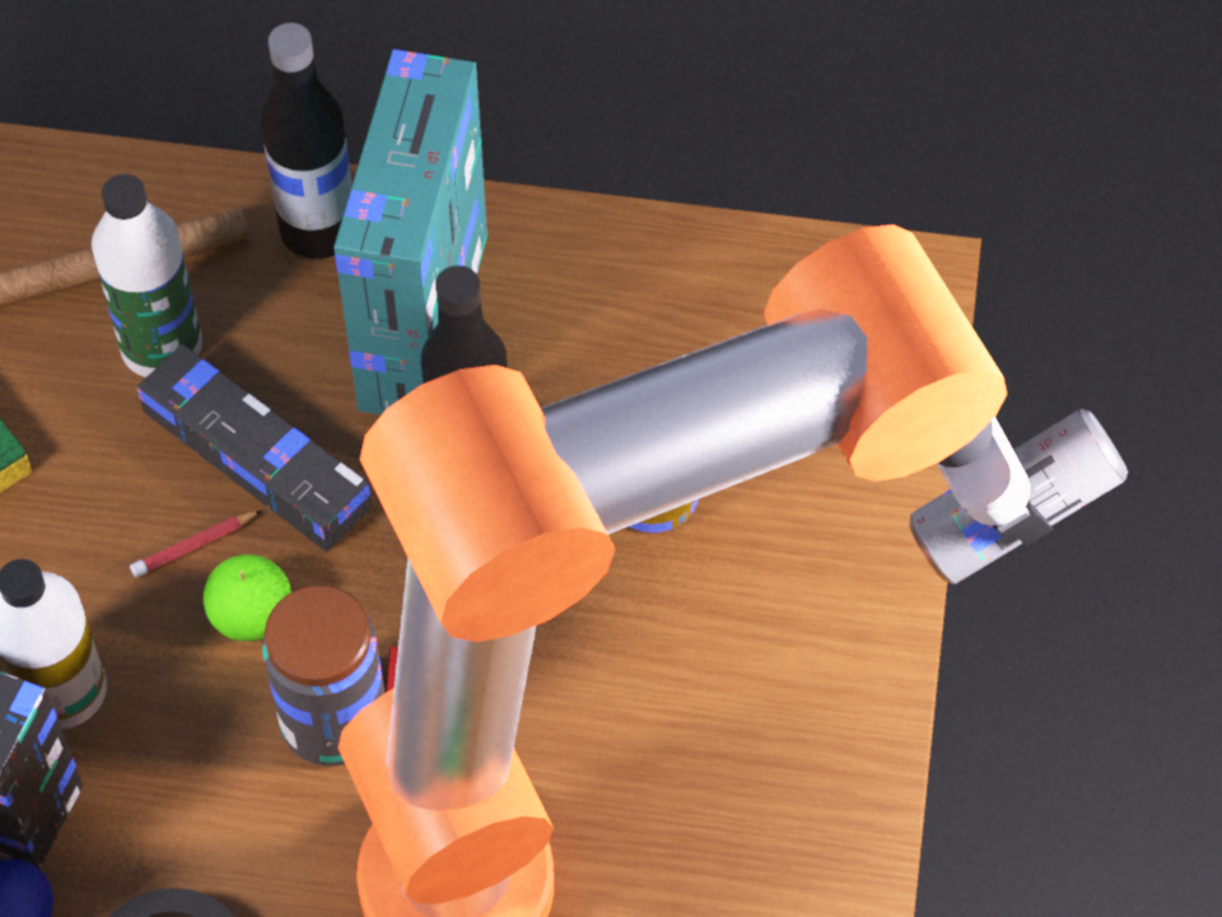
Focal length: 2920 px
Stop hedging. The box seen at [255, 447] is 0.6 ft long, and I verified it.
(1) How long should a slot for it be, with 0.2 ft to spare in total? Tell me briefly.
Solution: That would be 0.8 ft.
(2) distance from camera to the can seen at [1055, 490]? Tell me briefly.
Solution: 5.7 ft.
